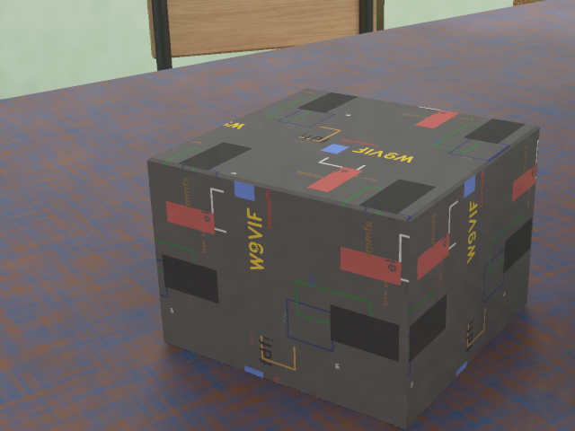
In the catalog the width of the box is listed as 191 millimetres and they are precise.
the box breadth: 191 millimetres
